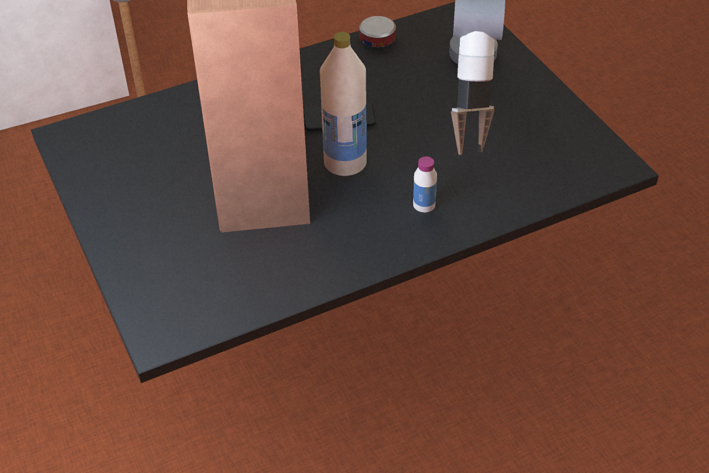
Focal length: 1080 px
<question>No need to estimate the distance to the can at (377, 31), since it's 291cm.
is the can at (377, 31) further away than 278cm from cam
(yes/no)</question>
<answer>Yes.</answer>
